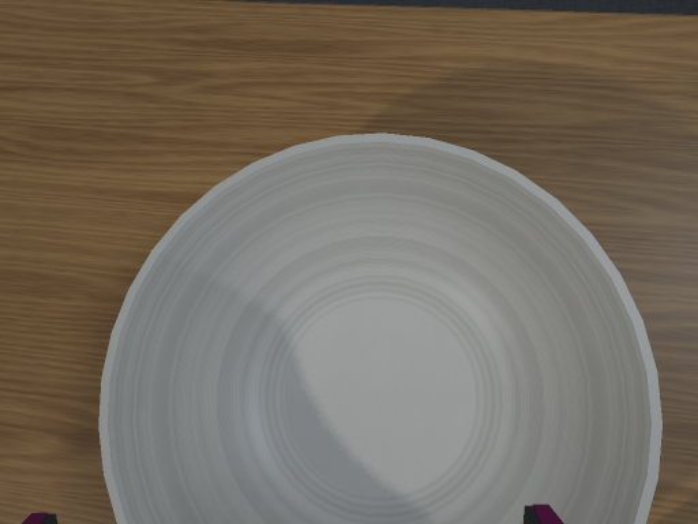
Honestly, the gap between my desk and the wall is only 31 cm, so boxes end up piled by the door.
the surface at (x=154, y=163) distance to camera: 27.7 cm.
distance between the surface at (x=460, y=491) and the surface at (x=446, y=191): 11 cm.
